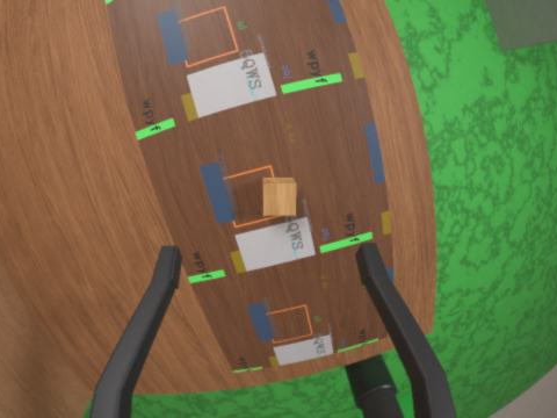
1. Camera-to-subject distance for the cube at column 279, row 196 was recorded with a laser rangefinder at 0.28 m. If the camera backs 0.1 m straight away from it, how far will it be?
0.38 m
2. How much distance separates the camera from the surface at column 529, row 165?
around 1.267 m
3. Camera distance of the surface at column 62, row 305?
around 0.348 m
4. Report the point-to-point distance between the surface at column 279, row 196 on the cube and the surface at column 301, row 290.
around 0.147 m
